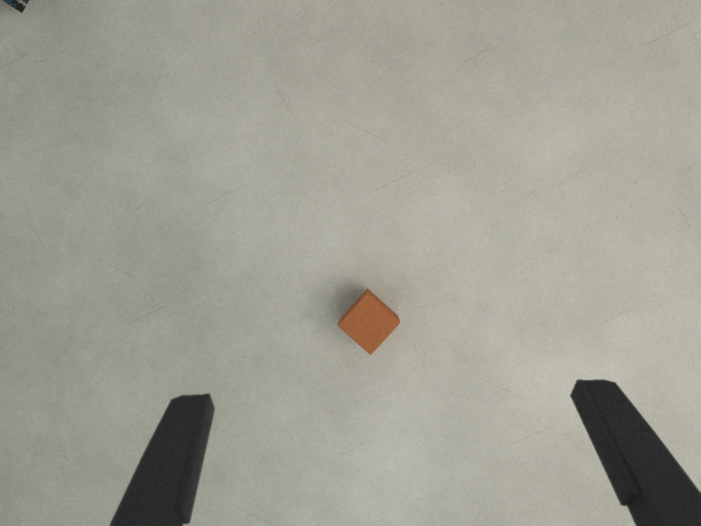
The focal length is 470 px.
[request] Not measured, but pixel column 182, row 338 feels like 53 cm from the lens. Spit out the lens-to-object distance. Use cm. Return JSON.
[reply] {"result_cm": 26}
